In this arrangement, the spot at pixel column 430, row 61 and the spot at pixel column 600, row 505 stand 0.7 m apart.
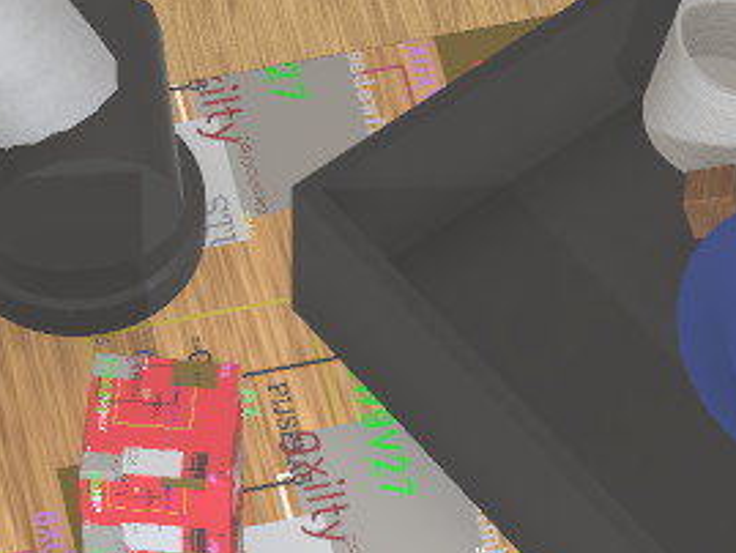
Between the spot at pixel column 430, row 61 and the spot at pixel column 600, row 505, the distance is 0.7 m.
